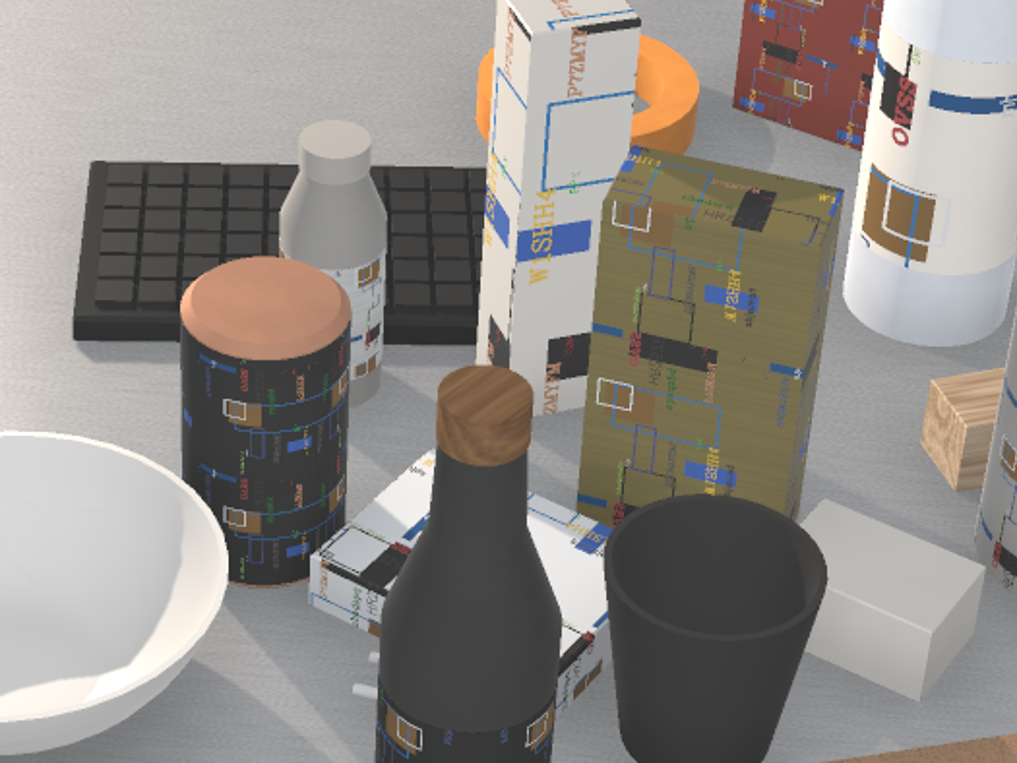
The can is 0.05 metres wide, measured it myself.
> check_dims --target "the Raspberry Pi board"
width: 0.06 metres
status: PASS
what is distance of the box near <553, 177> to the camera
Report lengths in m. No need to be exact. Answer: 0.96 metres.
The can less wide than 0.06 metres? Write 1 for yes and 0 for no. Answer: 1
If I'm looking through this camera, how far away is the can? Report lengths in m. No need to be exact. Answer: 0.89 metres.
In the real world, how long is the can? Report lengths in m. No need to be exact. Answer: 0.1 metres.
